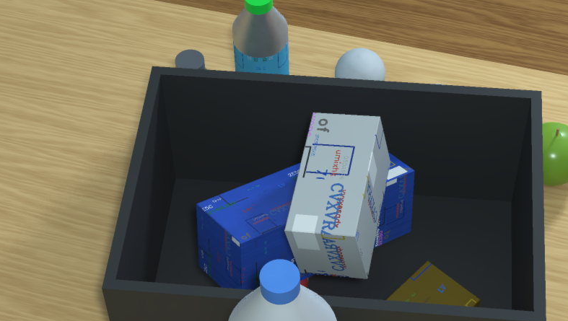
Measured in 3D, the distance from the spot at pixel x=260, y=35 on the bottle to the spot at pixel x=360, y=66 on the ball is 127 mm.
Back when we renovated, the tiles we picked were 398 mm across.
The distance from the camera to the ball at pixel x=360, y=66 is 1444 mm.
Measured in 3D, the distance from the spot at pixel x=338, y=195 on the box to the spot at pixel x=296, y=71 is 390 mm.
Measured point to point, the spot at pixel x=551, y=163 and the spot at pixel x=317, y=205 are 326 mm apart.
